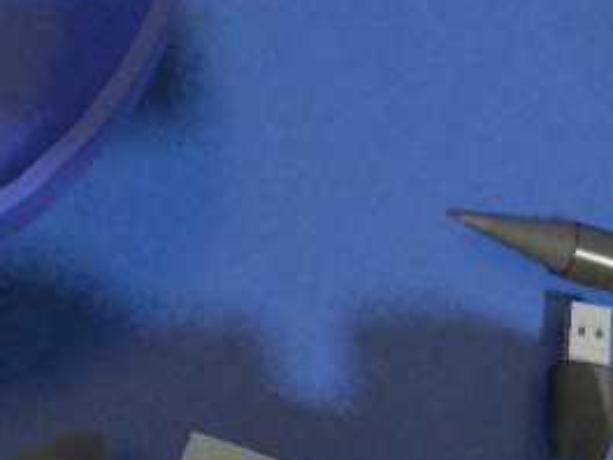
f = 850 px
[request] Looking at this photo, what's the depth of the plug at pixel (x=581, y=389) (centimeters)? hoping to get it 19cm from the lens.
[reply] Looks like 15.7 centimeters.
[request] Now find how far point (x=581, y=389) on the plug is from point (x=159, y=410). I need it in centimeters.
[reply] Estimated: 7.9 centimeters.
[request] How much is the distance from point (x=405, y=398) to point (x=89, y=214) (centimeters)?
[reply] That's roughly 7.3 centimeters.
